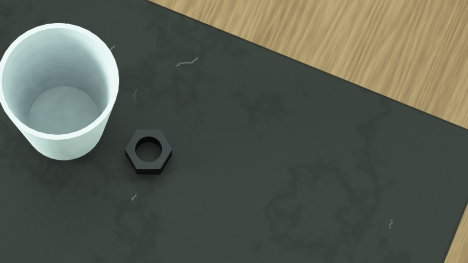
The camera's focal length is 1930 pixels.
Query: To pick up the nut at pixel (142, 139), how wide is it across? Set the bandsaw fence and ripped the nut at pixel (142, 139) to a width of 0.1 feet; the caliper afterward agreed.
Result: Edge to edge, the nut at pixel (142, 139) spans 0.1 feet.
